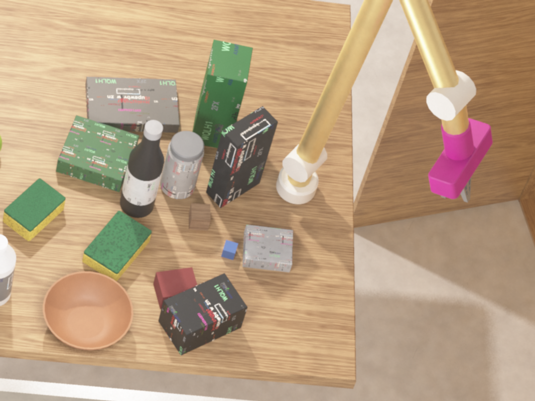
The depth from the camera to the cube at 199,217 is 3.8 m.
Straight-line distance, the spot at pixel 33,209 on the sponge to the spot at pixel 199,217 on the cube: 0.3 m.
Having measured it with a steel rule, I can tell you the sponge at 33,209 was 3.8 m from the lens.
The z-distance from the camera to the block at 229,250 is 3.8 m.
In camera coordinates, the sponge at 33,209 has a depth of 3.8 m.
